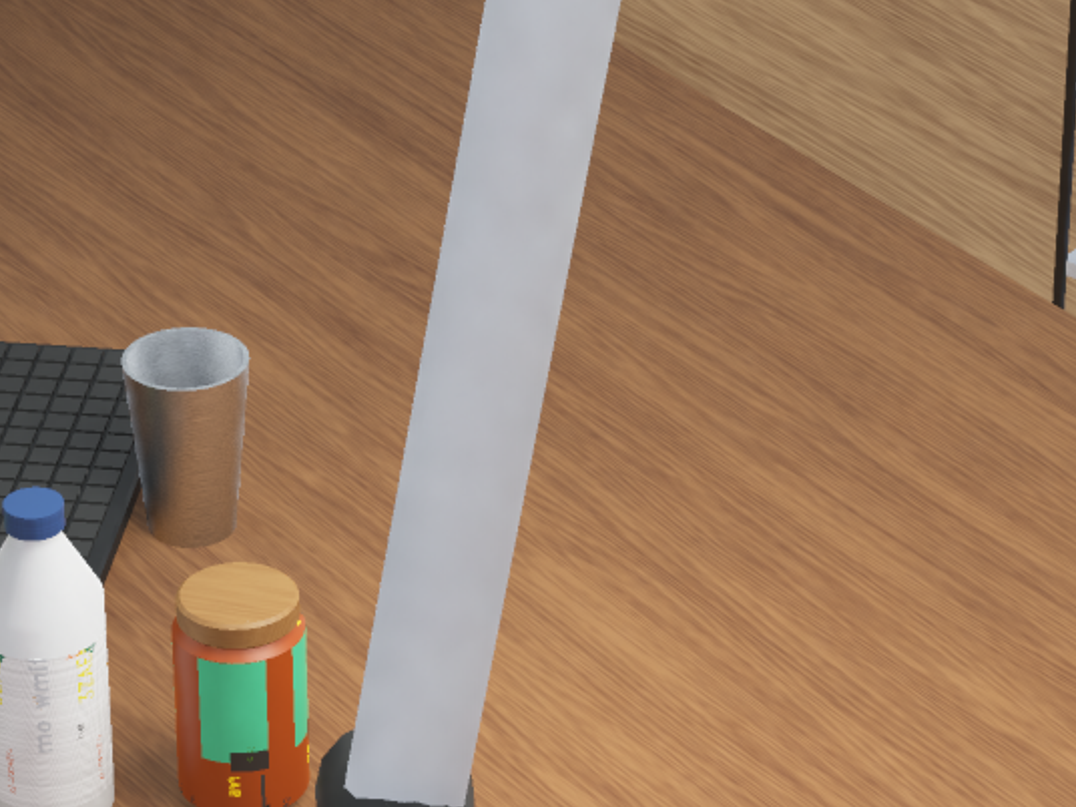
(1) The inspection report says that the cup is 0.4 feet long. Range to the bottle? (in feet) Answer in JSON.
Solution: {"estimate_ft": 8.2}
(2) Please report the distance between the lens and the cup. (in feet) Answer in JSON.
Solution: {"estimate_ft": 9}
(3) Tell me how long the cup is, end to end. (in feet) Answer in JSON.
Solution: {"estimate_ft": 0.4}
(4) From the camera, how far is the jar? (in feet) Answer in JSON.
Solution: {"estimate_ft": 8.2}
